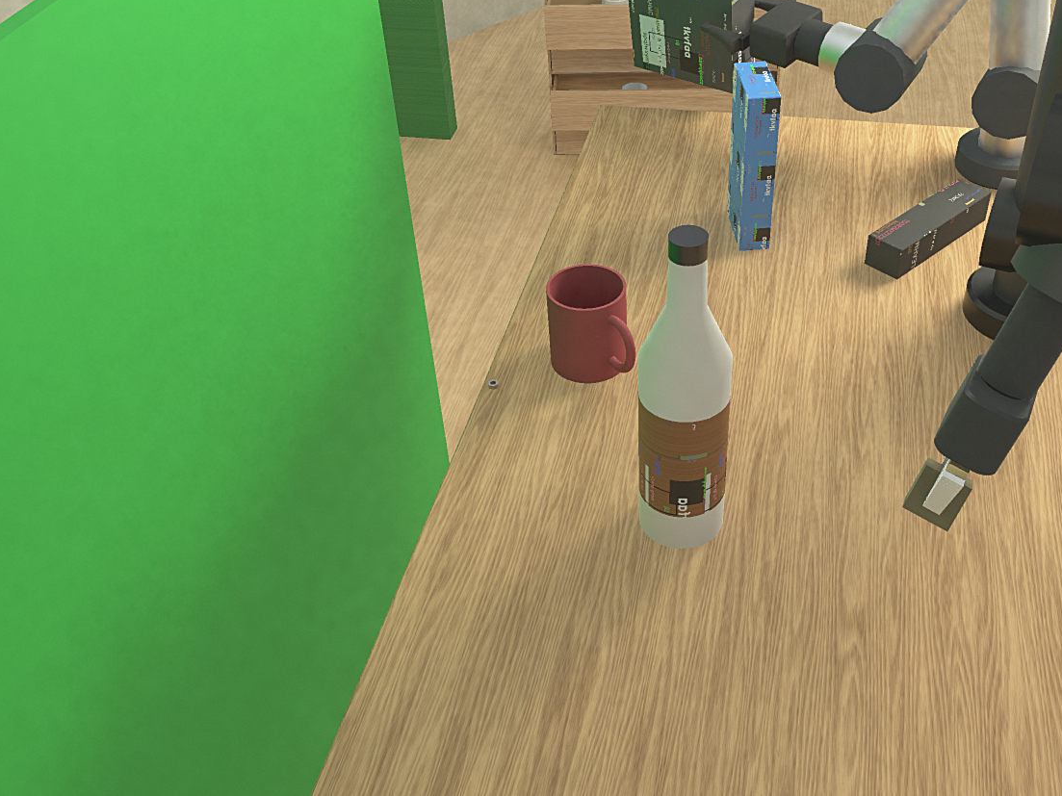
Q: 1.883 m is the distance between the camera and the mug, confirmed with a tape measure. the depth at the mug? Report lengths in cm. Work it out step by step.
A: Depth ≈ 188.3 cm, as given
There's nothing to calculate: the depth is 188.3 cm.
